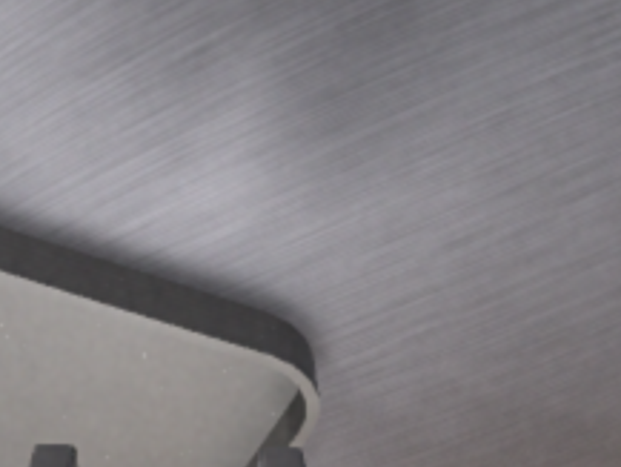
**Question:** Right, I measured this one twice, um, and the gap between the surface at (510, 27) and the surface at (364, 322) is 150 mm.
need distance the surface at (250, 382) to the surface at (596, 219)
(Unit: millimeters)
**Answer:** ~187 mm

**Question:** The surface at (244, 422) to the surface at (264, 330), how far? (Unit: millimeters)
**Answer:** ~74 mm

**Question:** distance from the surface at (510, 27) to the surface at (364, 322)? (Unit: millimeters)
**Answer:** 150 mm

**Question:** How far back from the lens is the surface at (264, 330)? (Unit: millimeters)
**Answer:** ~286 mm

